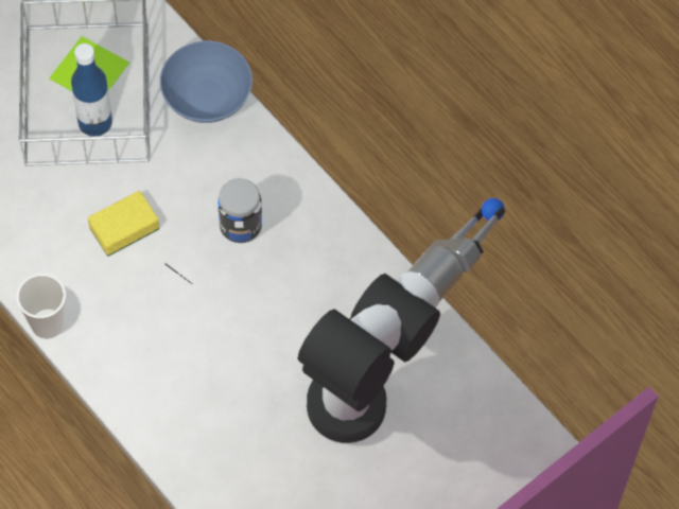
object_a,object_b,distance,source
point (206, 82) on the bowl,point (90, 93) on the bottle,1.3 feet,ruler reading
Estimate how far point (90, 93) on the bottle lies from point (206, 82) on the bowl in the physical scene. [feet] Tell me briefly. I get 1.3 feet.
